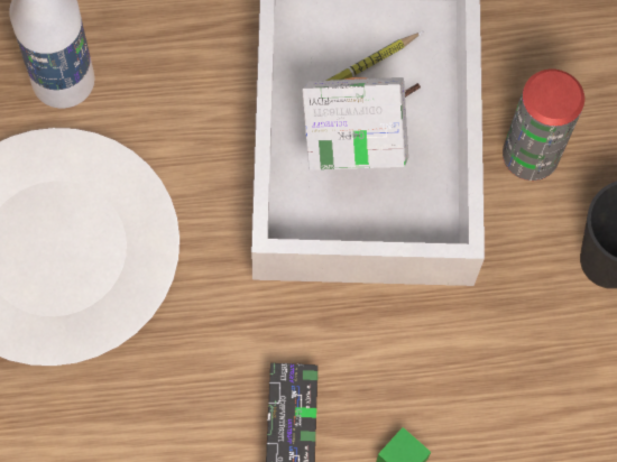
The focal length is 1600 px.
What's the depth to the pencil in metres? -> 1.51
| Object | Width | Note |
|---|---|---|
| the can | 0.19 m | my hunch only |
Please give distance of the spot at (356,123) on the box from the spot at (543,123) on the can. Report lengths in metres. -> 0.16
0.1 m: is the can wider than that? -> nope
